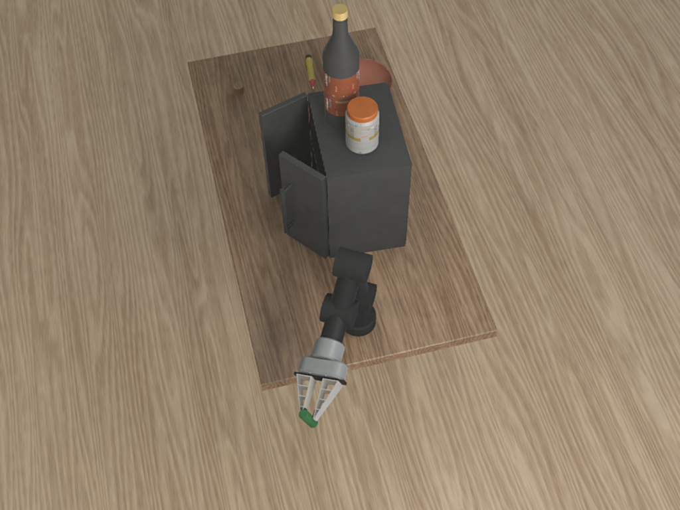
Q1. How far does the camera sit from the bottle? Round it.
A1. The bottle sits 192cm from the camera.

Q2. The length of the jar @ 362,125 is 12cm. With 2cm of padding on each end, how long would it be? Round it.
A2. That comes to 16cm.

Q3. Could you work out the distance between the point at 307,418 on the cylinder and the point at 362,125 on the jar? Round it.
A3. The Euclidean distance from the point at 307,418 on the cylinder to the point at 362,125 on the jar measures 60cm.

